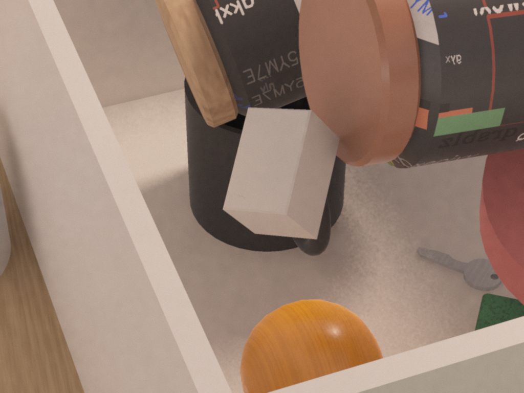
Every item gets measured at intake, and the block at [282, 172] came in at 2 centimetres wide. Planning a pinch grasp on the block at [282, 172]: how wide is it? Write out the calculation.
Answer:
Real size ≈ 2.0 cm (given)
No estimate is needed, so the answer is 2.0 cm.
